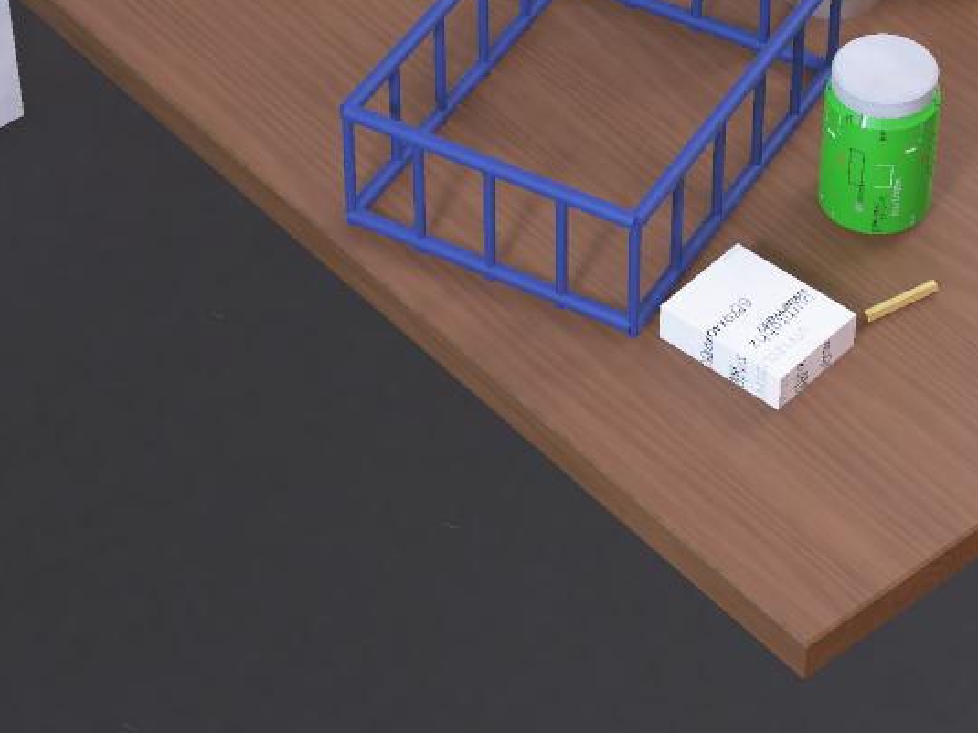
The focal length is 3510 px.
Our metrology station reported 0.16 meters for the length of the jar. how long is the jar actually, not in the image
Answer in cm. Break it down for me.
Actual size = 16.0 cm (as stated)
No estimate is needed, so the answer is 16.0 cm.
